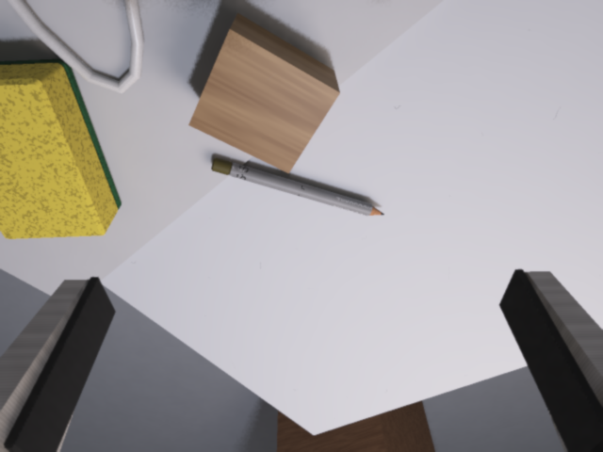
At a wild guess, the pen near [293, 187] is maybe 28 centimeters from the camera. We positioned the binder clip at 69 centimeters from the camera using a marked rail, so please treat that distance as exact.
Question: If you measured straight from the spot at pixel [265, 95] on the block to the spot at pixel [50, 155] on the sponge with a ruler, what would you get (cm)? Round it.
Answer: 11 centimeters

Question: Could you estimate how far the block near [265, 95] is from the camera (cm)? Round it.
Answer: 19 centimeters

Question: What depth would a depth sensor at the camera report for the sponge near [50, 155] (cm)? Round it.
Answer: 20 centimeters

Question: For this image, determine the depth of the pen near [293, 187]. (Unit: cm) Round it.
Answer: 25 centimeters

